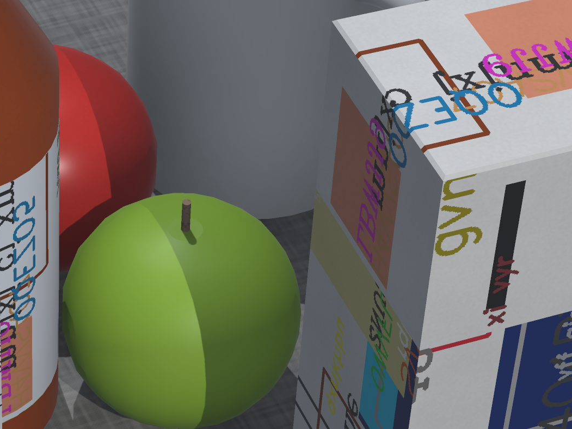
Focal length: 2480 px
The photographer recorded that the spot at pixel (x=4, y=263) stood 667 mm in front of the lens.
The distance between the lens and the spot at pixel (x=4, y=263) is 667 mm.
